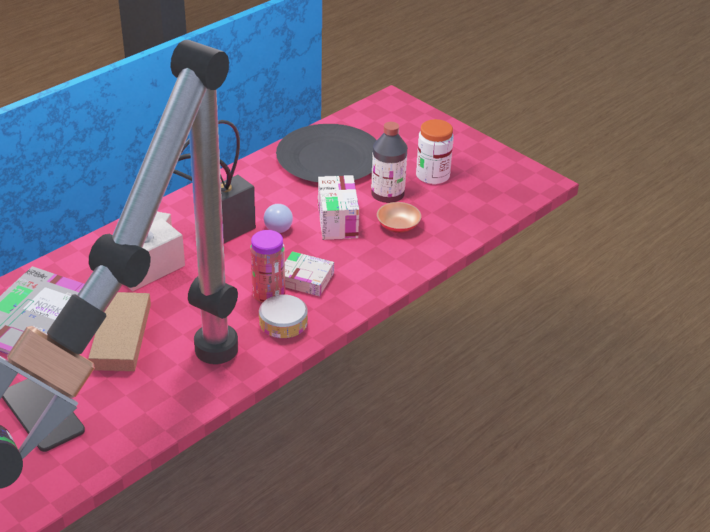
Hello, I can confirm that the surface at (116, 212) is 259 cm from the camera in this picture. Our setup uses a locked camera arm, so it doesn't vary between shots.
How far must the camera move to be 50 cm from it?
209 cm
